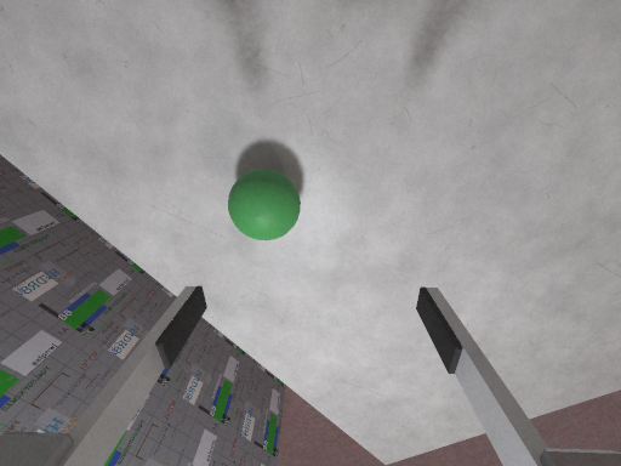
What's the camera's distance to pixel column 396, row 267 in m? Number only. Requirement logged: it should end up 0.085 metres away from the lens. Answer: 0.301
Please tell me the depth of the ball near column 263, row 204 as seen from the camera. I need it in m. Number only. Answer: 0.201
